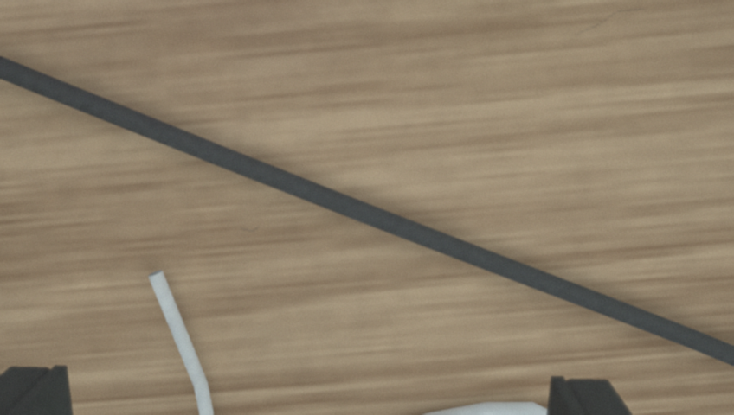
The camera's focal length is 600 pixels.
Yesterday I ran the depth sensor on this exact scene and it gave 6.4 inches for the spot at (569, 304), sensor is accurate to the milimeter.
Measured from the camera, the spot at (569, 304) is 6.4 inches away.
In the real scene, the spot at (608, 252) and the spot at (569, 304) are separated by 0.7 inches, point to point.
